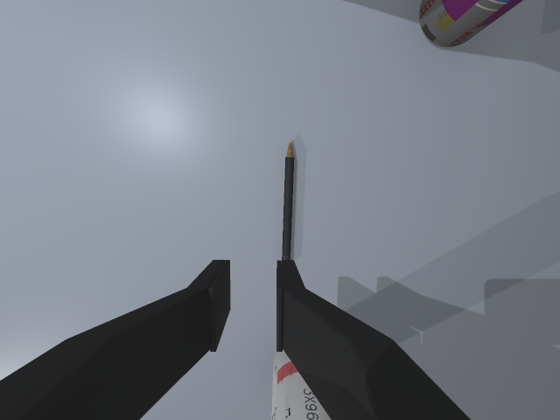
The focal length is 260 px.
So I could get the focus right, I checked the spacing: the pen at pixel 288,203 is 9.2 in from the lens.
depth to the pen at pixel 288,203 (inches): 9.2
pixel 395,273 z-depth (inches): 9.9
